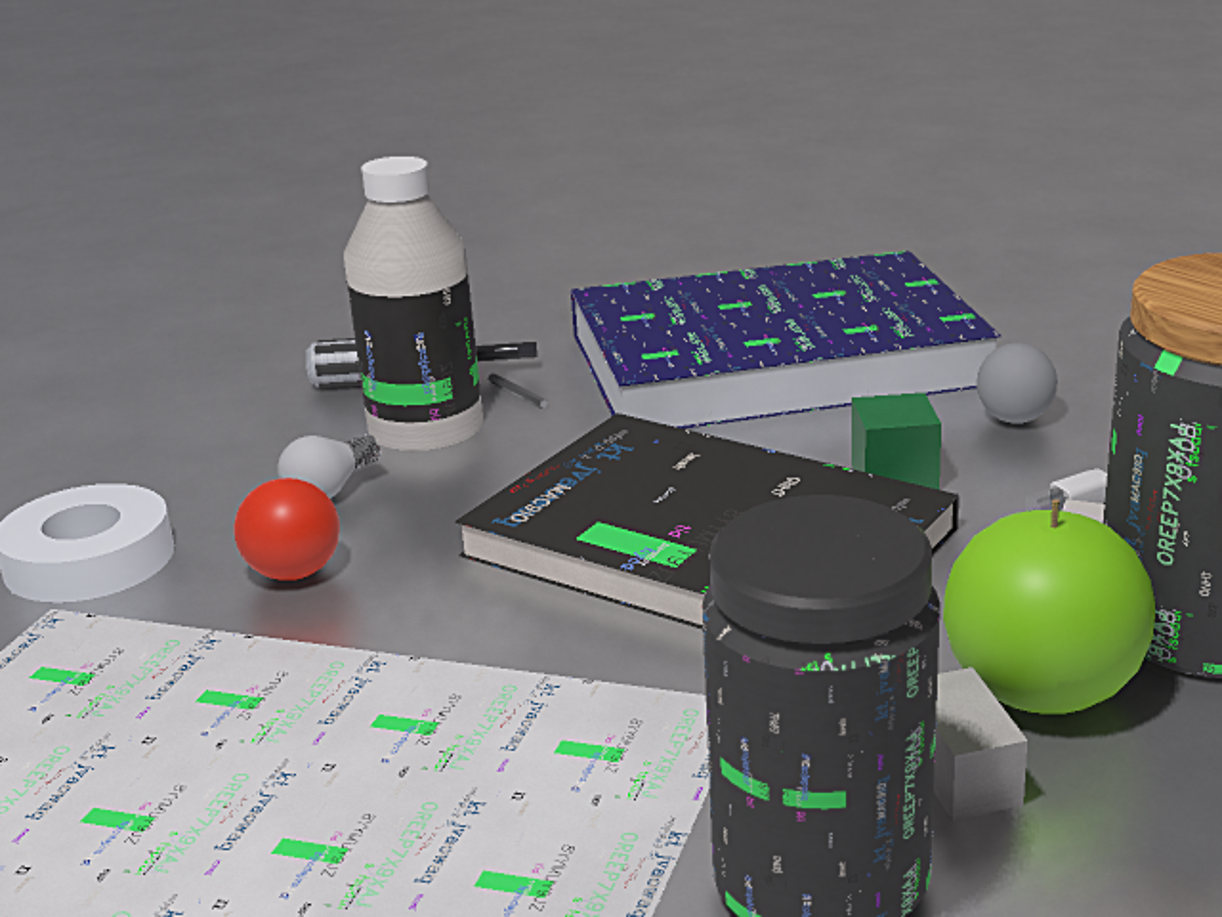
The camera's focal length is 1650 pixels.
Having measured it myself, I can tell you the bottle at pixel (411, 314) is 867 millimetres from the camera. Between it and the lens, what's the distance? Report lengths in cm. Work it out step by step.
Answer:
Distance = 86.7 cm (from the question)
There's nothing to calculate: the depth is 86.7 cm.
